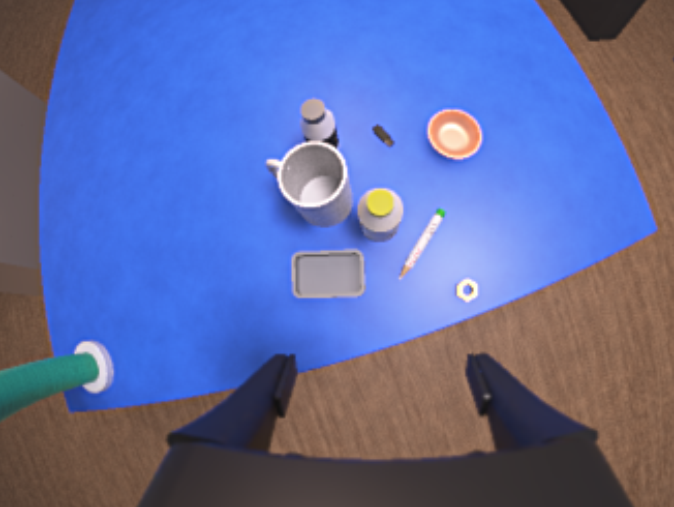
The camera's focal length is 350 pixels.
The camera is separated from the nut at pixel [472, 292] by 45 cm.
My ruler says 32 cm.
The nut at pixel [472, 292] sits 32 cm from the camera.
